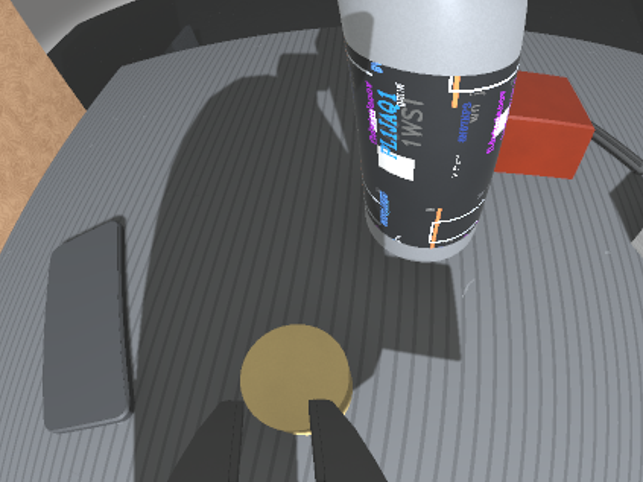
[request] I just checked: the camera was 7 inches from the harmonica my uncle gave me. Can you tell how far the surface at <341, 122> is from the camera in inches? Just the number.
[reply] 10.9
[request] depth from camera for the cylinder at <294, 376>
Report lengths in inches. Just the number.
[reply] 5.8
